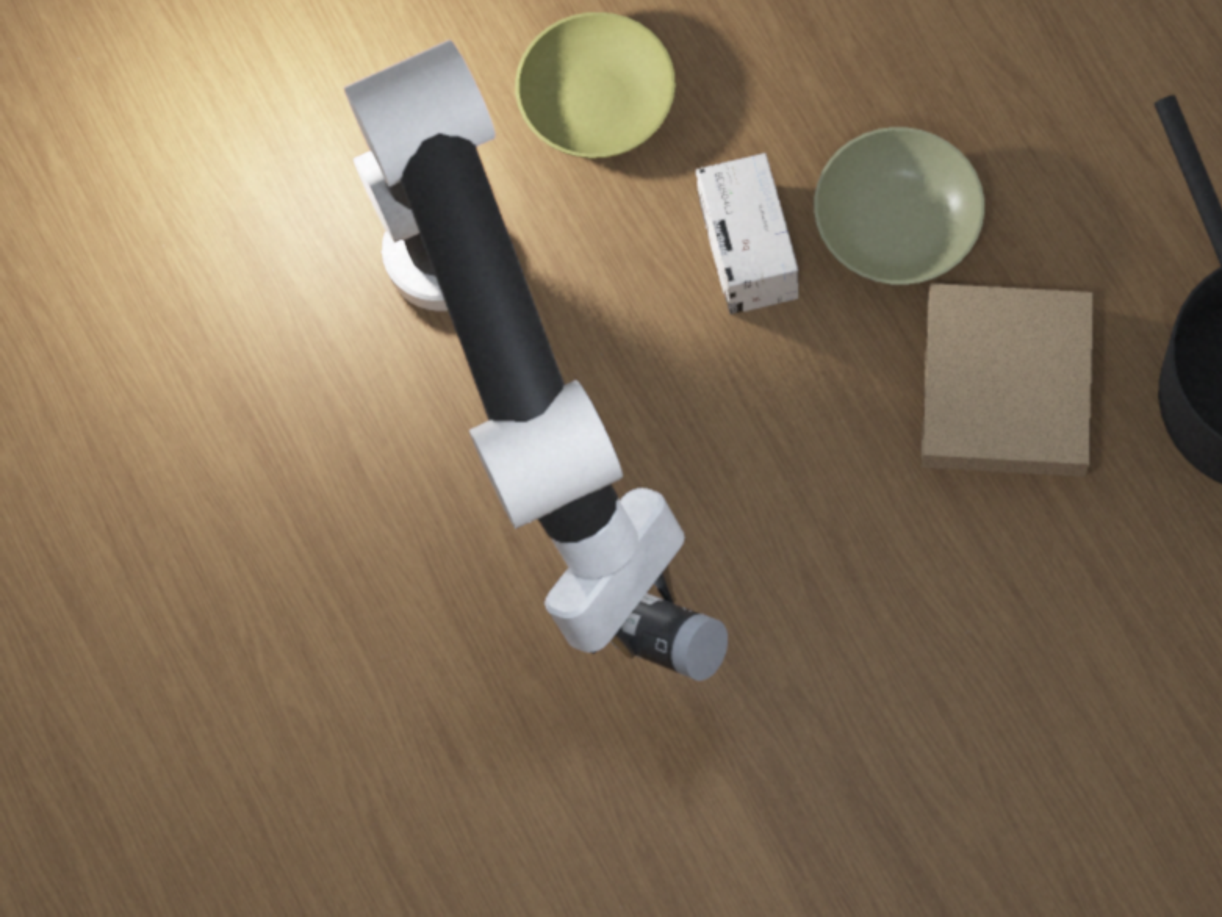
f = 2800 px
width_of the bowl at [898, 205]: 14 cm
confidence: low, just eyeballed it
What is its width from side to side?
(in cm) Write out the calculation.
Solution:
Distance ≈ 269.1 cm
Edges: (816, 197), (983, 214)
Apparent size = √((983 - 816)² + (214 - 197)²) = 168 px
Physical size = distance · apparent size / focal length = 269.1 · 168 / 2800 = 16.1 cm
